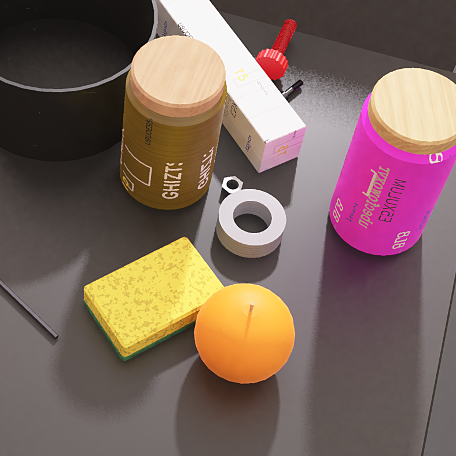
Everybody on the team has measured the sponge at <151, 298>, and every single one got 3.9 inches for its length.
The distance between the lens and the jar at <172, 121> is 34.9 inches.
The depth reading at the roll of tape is 38.6 inches.
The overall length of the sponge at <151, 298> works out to 3.9 inches.
